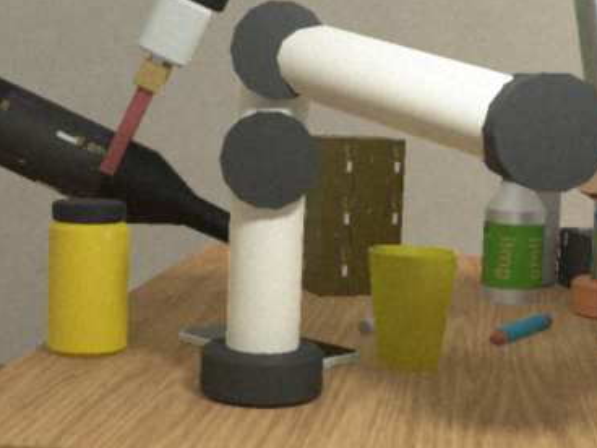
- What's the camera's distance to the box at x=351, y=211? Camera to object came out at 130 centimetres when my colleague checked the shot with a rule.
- The camera sees the box at x=351, y=211 at a depth of 130 centimetres.
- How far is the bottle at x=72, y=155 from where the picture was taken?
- The bottle at x=72, y=155 sits 116.4 centimetres from the camera.
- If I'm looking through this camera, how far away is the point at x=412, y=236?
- The depth of the point at x=412, y=236 is 444.1 centimetres.
